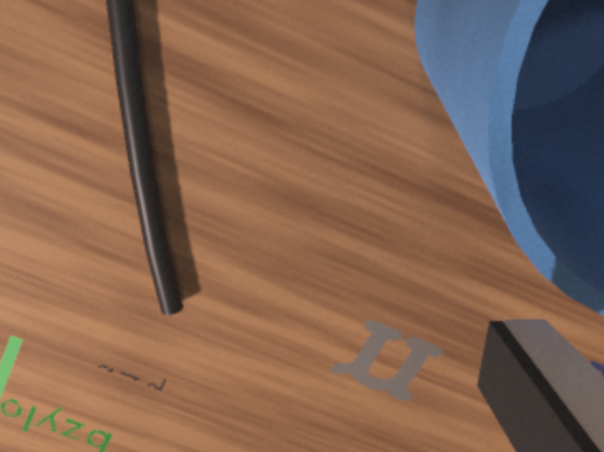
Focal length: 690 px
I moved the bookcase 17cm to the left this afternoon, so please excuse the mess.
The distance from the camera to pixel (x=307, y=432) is 22cm.
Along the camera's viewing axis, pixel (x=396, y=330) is 20cm out.
